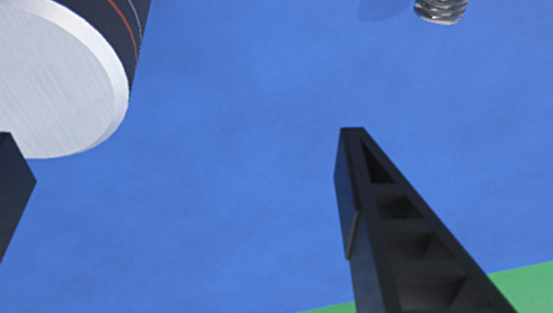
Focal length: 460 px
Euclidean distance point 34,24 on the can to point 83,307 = 426 mm
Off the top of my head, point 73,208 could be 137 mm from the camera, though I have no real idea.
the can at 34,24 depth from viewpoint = 135 mm
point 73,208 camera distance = 373 mm
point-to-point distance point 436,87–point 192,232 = 235 mm
